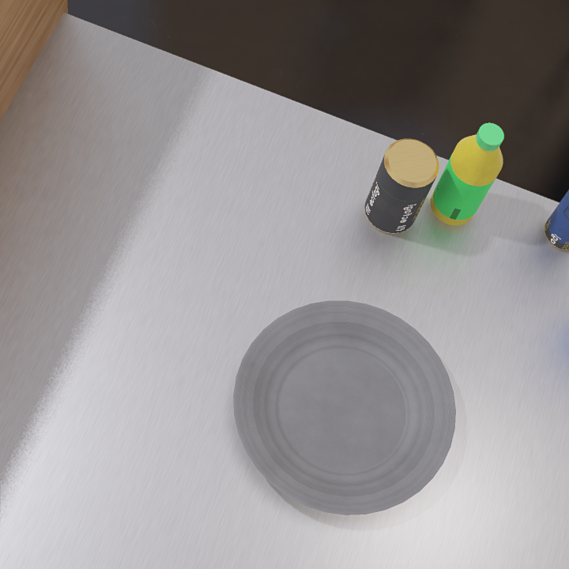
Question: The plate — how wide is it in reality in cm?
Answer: Just about 25 cm.

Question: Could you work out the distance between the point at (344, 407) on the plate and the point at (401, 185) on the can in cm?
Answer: Straight line: 26 cm.

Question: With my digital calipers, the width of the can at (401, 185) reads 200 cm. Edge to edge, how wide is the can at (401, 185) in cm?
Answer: It looks closer to 6 cm, so I'd double-check that 200 cm.

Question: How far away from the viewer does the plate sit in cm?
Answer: 129 cm from the camera.

